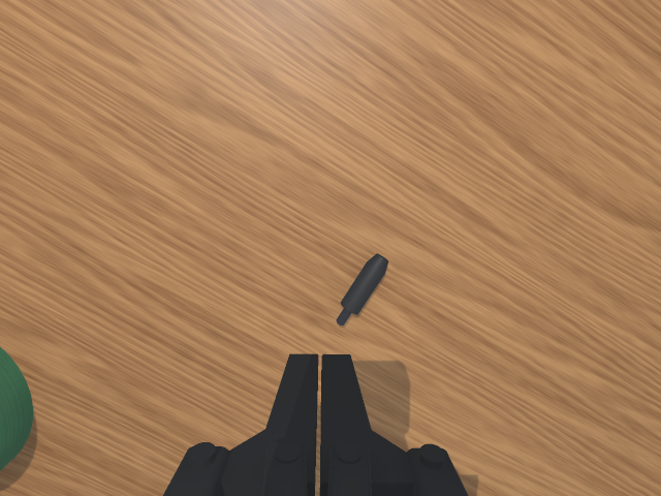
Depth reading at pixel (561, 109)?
about 19.9 cm
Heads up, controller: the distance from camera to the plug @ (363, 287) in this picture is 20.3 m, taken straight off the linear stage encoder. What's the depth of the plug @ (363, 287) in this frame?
Roughly 20.3 cm. The 20.3 m figure must have the wrong number or unit.
